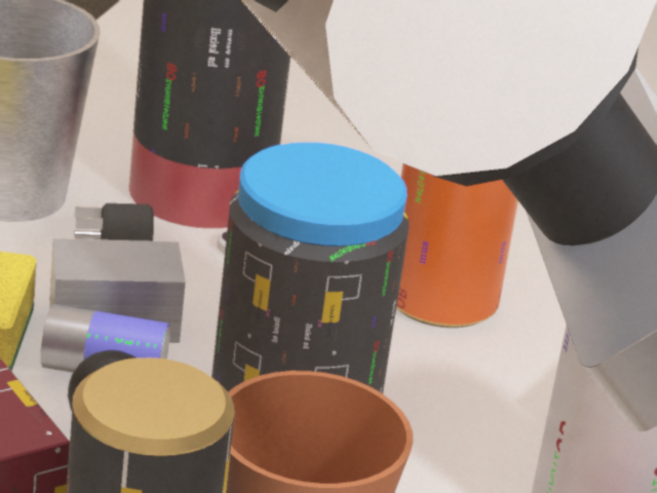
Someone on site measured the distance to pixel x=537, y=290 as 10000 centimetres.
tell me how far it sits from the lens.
I think there's been a mix-up: it looks like 118.8 centimetres, not 10000 centimetres.

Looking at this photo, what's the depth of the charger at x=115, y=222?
115.5 centimetres.

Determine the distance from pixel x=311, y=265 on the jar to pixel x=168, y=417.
16.9 centimetres.

